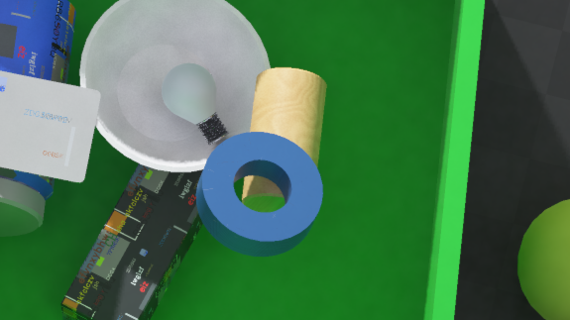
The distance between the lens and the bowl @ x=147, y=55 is 2.3 metres.
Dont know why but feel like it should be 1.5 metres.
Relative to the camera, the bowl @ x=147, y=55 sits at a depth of 2.3 metres.
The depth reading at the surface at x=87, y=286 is 2.2 metres.
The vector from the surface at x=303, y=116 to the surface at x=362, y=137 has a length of 0.1 metres.
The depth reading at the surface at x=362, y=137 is 2.3 metres.
